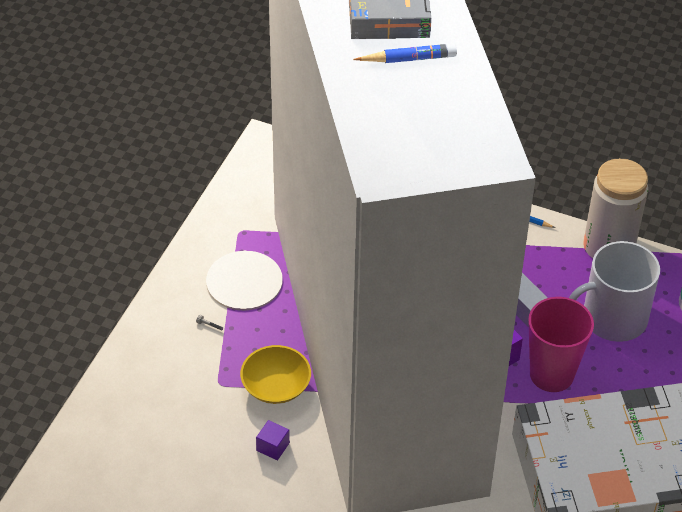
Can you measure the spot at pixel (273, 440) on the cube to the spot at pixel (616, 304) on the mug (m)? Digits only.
0.48
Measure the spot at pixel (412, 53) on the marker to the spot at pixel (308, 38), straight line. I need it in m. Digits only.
0.12
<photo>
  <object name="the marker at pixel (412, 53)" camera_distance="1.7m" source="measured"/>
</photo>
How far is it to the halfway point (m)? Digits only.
0.85
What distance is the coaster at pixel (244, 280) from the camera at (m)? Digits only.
2.23
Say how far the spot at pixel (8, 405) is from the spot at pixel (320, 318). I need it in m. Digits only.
1.06
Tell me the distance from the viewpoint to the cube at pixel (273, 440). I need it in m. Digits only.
2.03
